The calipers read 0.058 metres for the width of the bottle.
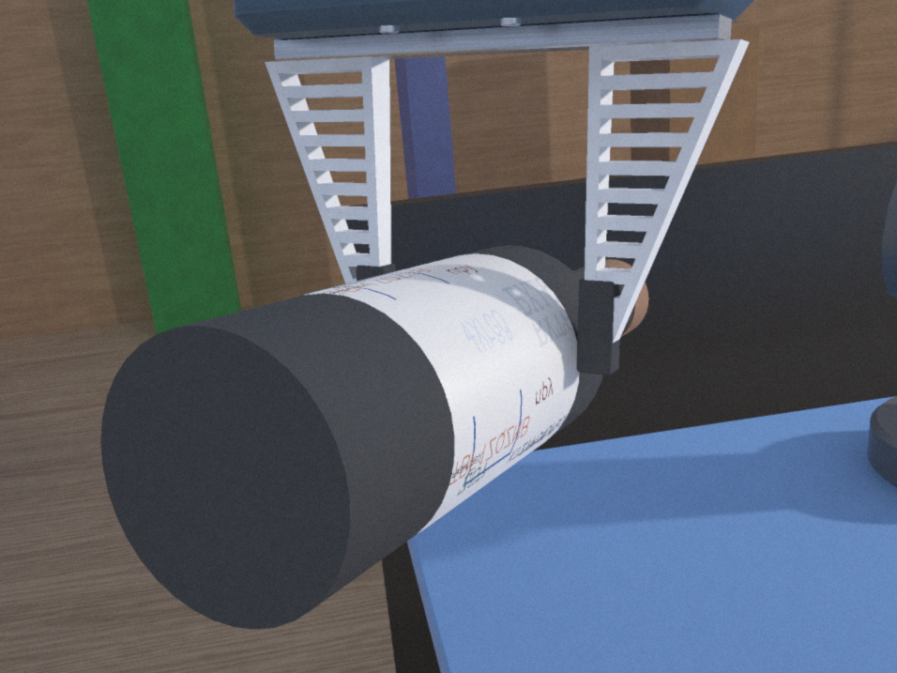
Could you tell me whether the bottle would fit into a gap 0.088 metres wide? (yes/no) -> yes
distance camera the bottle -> 0.177 metres
